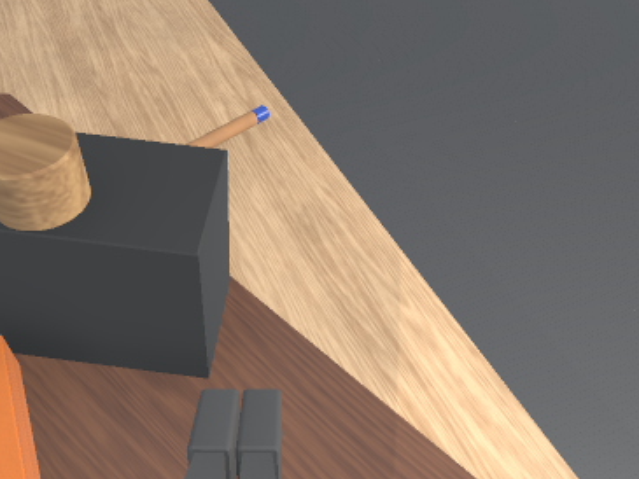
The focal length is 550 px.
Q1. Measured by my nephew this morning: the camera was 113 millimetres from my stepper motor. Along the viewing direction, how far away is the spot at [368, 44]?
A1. Approximately 1801 millimetres

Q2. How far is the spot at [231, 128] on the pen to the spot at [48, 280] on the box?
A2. Approximately 202 millimetres

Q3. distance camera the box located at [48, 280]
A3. Approximately 216 millimetres

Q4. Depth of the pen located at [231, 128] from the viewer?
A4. Approximately 388 millimetres

